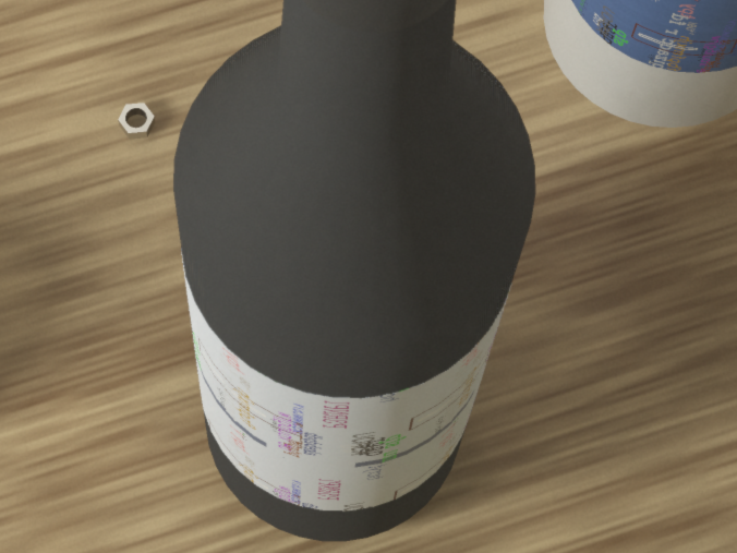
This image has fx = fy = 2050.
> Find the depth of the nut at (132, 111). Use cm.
63.2 cm
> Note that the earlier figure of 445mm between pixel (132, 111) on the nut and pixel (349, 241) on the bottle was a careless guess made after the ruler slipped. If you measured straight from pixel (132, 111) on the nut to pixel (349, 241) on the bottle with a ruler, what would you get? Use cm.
25.2 cm
